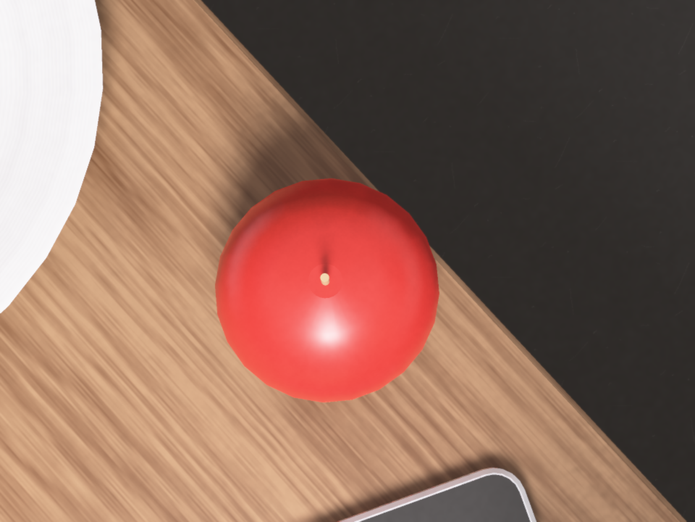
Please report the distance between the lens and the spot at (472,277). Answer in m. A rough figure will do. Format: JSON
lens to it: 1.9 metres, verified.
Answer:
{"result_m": 1.9}
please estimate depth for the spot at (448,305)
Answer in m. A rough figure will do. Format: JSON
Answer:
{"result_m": 0.64}
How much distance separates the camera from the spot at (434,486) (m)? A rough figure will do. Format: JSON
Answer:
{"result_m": 0.63}
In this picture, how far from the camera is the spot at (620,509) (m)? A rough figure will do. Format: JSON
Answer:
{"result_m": 0.63}
